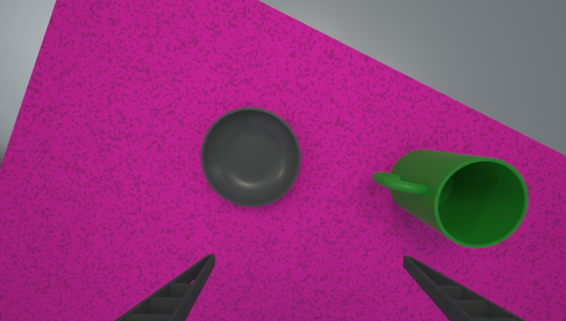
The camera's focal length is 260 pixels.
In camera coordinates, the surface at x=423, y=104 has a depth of 30 cm.
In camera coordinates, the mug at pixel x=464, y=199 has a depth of 28 cm.
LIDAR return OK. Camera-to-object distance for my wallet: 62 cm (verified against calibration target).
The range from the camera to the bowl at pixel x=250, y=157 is 30 cm.
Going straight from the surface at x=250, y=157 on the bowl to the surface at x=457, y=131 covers 24 cm.
